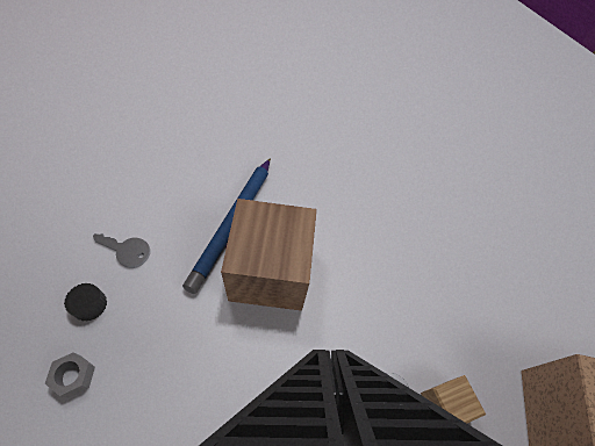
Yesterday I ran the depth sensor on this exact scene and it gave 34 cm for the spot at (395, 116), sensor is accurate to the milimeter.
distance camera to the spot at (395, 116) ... 34 cm
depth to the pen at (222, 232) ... 26 cm
